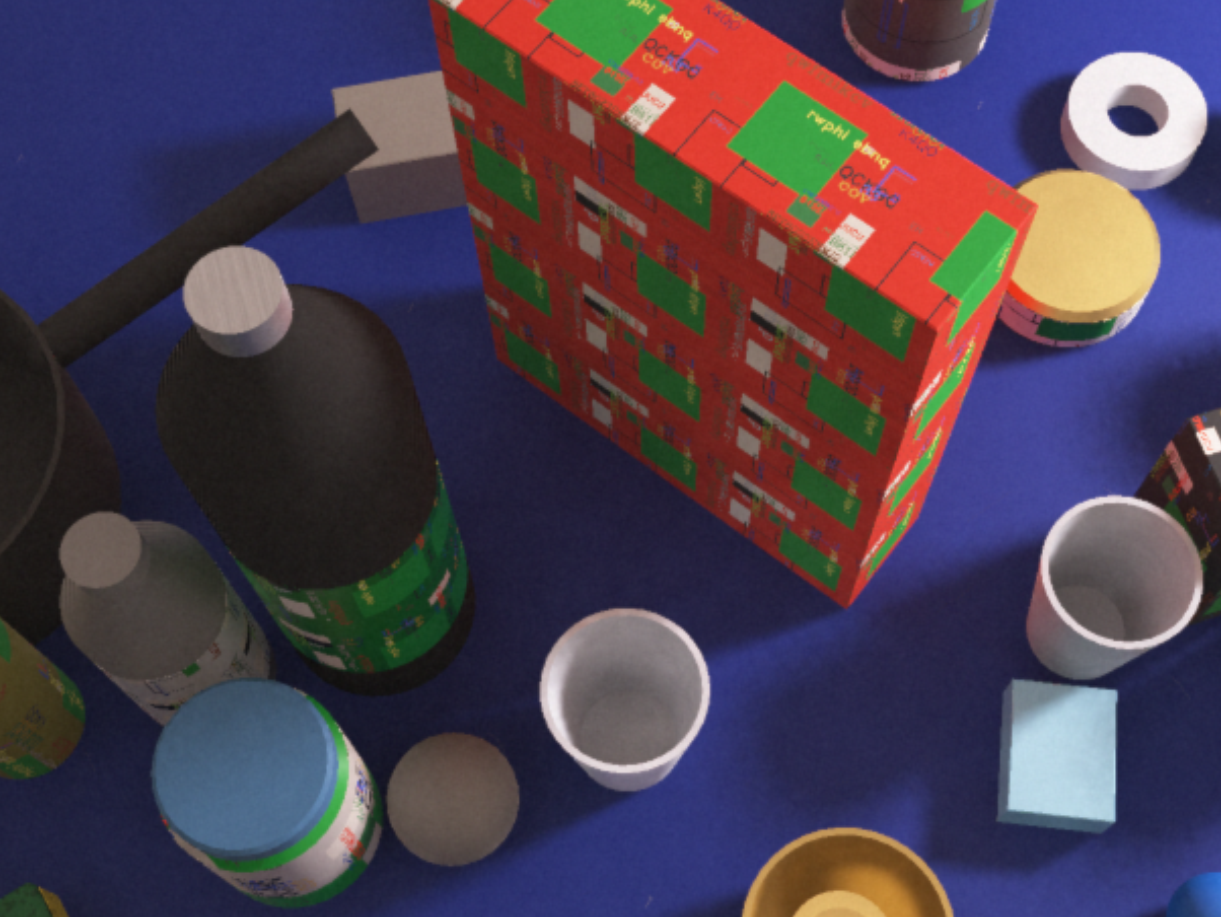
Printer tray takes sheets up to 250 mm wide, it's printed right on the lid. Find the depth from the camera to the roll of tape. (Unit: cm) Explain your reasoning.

True size ~ 6.9 cm
Edge pixels: (1072, 92), (1197, 146)
Apparent size = sqrt((1197 - 1072)**2 + (146 - 92)**2) = 136 px
Focal length ~ 1770 px
Depth = focal length * true size / apparent size = 1770 * 6.9 / 136 = 89.8 cm
